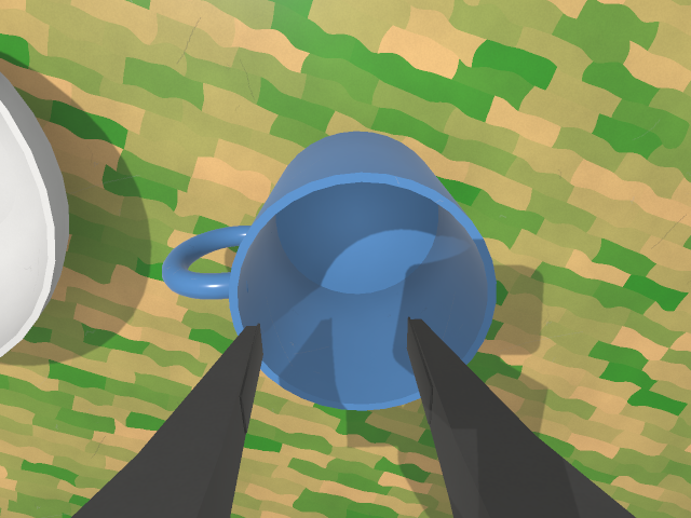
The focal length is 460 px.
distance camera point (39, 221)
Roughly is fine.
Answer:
Roughly 24 cm from the viewpoint.
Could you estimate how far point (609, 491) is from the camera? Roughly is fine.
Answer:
That's 32 cm.
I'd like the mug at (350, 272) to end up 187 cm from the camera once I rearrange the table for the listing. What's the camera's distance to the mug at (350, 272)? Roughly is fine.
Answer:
Maybe 25 cm.
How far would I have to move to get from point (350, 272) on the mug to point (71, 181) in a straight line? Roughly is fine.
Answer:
I get 15 cm.
